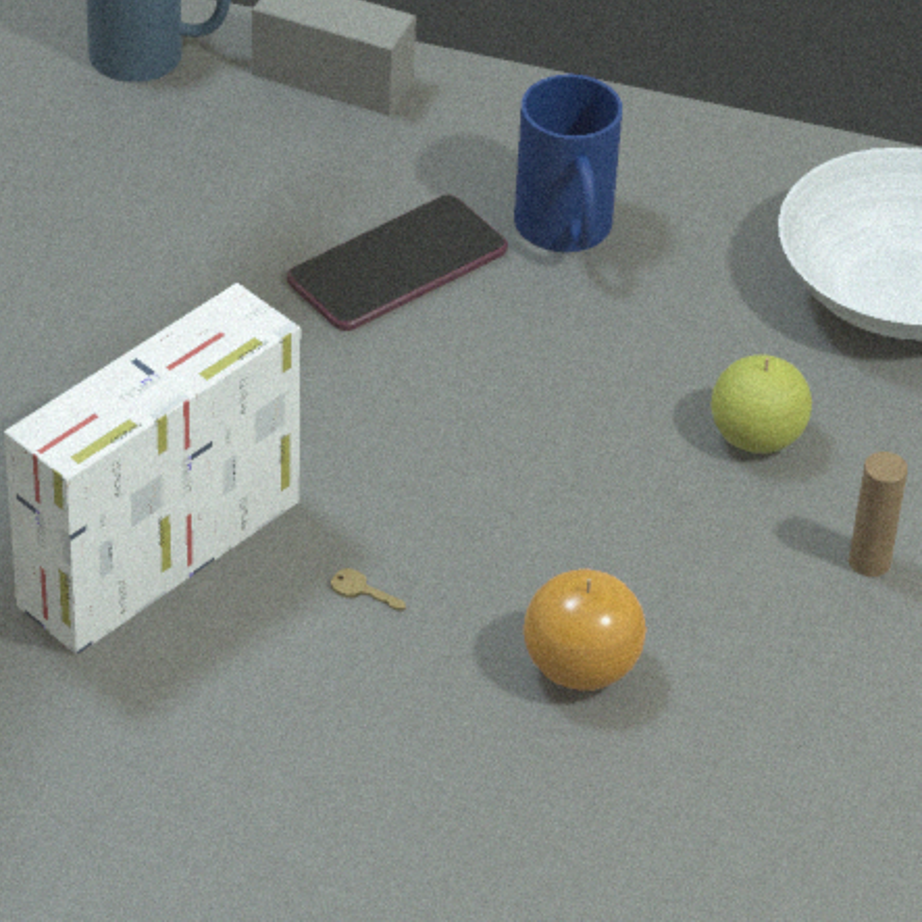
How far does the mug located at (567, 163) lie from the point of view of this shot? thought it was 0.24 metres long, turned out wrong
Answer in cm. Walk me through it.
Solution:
True size ≈ 12.2 cm
Edges: (562, 251), (573, 75)
Apparent size = sqrt((573 - 562)^2 + (251 - 75)^2) = 176 px
Focal length ≈ 3510 px
Distance = focal length * true size / apparent size = 3510 * 12.2 / 176 = 243.3 cm
